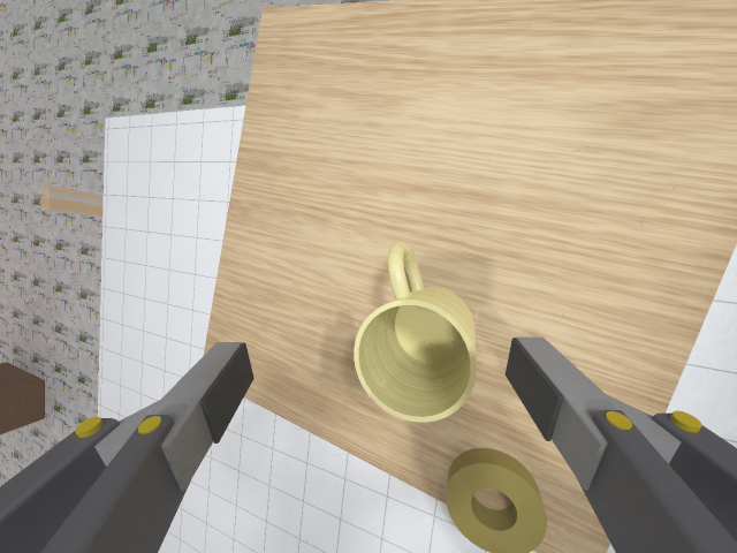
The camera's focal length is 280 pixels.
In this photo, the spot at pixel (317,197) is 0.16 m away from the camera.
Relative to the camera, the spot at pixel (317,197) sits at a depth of 0.16 m.
